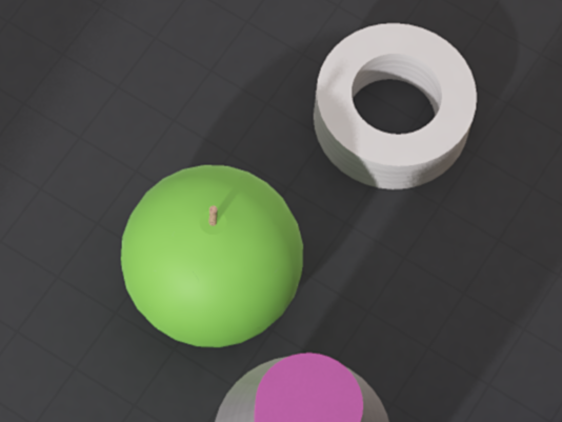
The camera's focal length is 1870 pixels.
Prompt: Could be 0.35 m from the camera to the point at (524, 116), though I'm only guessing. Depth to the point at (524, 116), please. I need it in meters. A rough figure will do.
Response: 0.68

